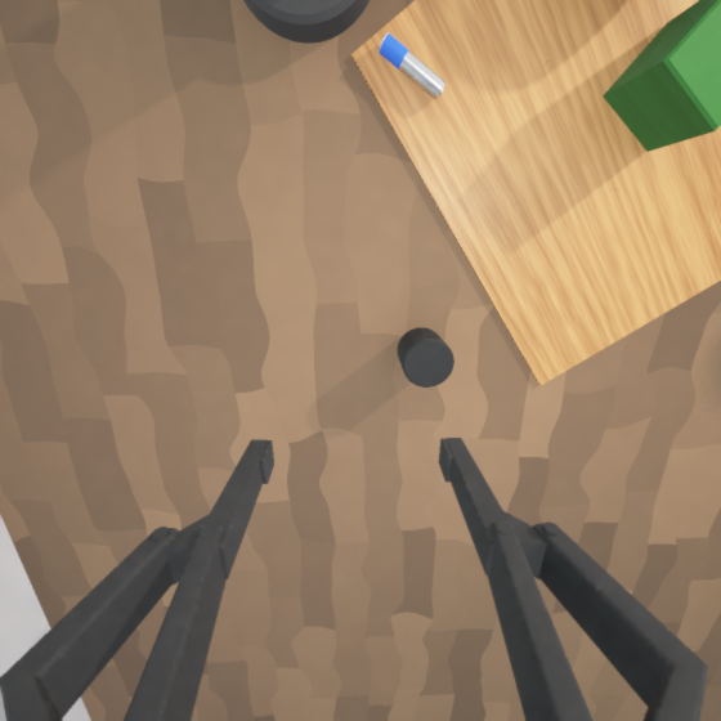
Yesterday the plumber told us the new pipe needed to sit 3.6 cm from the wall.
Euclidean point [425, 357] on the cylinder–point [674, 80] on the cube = 19.8 cm.
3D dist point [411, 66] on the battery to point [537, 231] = 13.5 cm.
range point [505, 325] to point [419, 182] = 12.5 cm.
